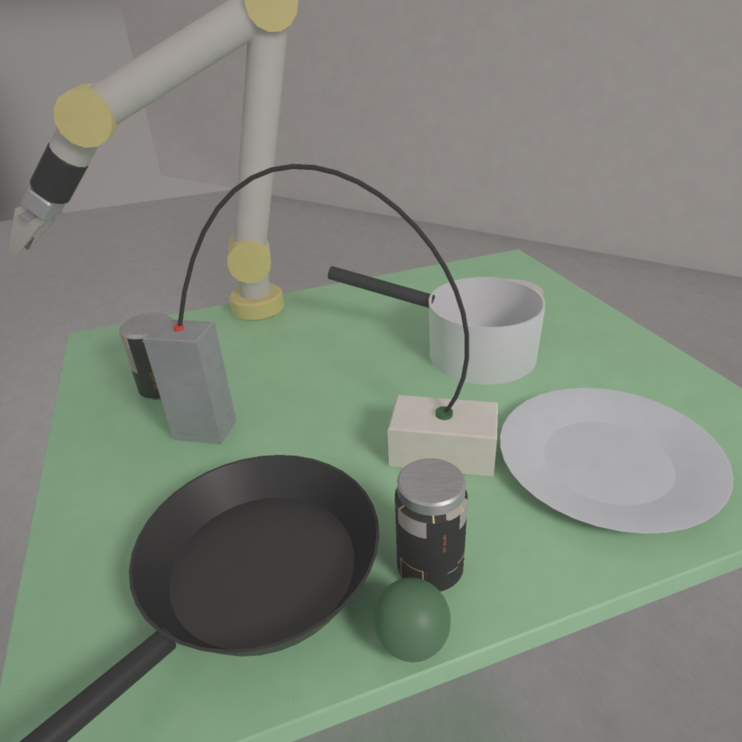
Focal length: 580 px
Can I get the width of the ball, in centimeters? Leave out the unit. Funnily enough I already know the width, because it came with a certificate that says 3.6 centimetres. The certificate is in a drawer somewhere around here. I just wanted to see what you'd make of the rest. 3.6
